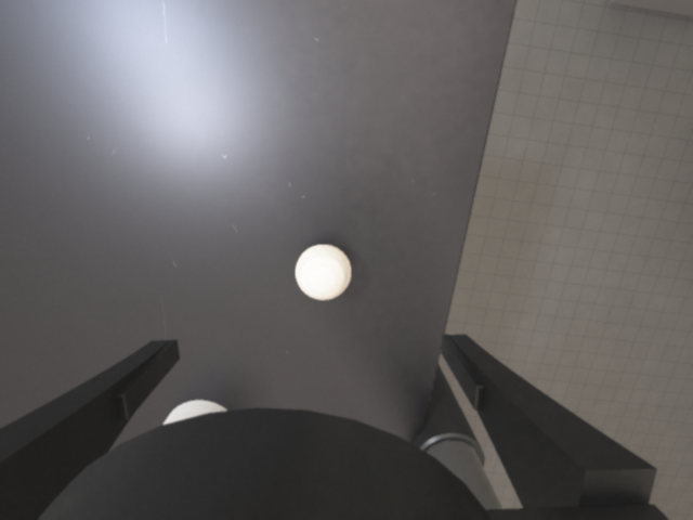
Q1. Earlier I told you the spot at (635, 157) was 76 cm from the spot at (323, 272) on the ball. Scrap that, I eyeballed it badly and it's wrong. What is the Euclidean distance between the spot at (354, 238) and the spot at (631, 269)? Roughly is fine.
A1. 118 cm

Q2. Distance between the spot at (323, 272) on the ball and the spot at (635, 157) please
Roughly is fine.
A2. 117 cm

